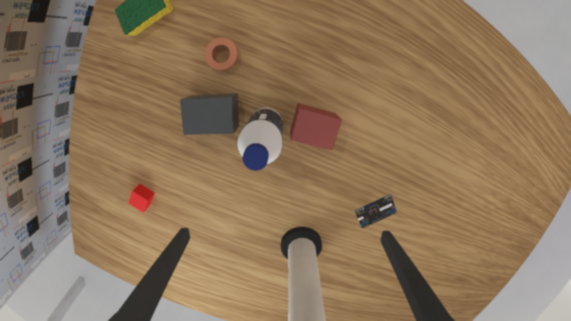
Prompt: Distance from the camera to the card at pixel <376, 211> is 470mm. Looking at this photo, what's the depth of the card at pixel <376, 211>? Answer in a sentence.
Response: It's 470mm away.

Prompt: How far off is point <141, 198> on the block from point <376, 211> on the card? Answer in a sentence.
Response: I get 431mm.

